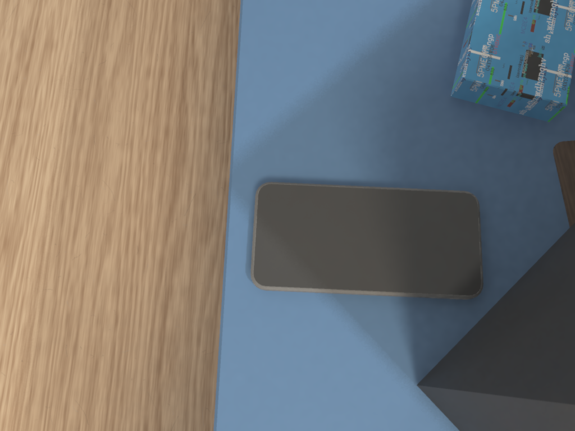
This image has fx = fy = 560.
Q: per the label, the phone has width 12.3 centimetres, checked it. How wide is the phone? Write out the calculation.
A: True size: about 12.3 cm (as stated)
There's nothing to calculate: the width is 12.3 cm.
